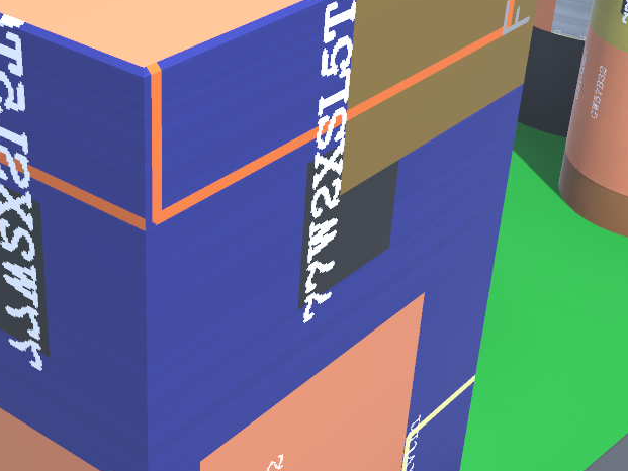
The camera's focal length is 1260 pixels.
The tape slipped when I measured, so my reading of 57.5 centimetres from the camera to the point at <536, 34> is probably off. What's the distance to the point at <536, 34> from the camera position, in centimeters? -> 48.5
